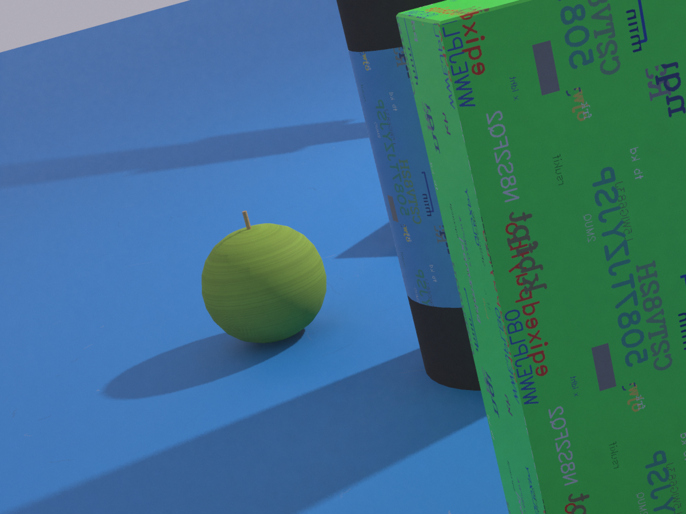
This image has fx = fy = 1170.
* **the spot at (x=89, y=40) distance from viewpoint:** 4003 mm
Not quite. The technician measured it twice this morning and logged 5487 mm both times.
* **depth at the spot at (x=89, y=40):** 5487 mm
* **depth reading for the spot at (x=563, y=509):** 473 mm
